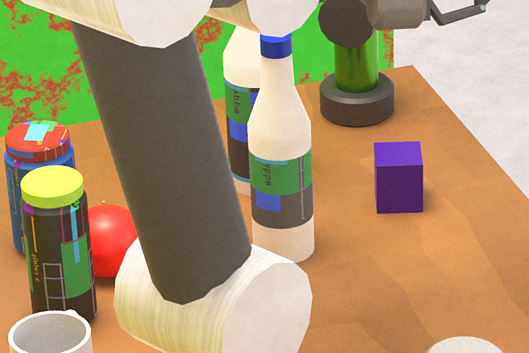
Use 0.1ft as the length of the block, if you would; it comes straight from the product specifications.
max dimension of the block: 0.1ft.
